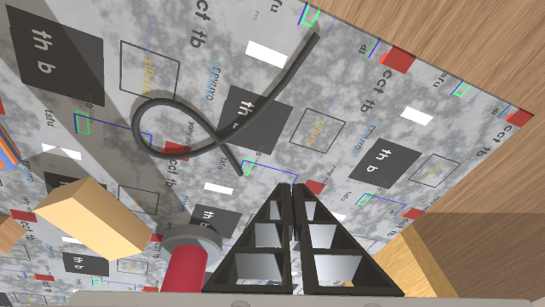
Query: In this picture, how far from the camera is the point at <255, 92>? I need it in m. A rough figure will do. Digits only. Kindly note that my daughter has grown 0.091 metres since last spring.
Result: 0.22
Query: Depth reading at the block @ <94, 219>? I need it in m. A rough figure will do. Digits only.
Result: 0.26
